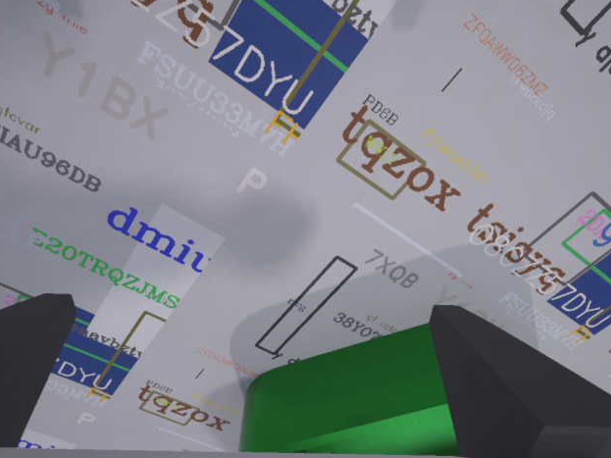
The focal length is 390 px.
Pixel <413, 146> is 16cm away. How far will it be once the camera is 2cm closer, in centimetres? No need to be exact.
14cm
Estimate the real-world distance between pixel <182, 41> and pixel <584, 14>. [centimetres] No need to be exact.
14cm
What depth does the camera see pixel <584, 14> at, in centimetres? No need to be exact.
14cm
